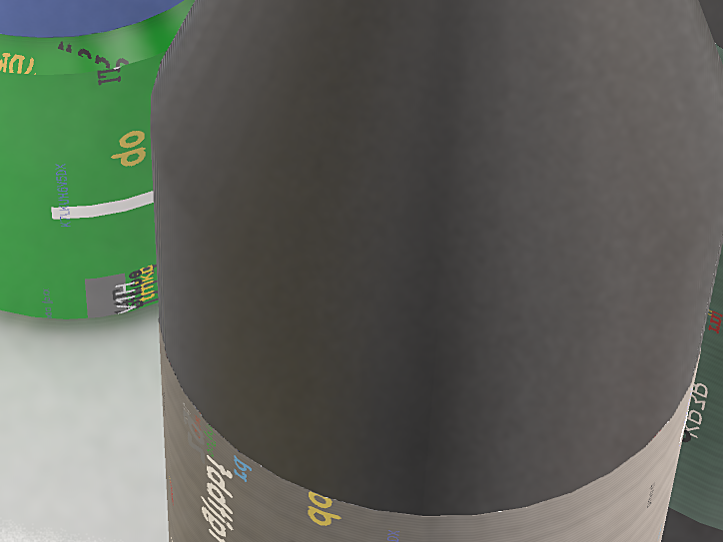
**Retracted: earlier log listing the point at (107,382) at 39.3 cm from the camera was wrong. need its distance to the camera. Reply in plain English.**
Depth: 51 cm.

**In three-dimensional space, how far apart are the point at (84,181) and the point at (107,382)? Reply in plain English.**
Looks like 5 cm.

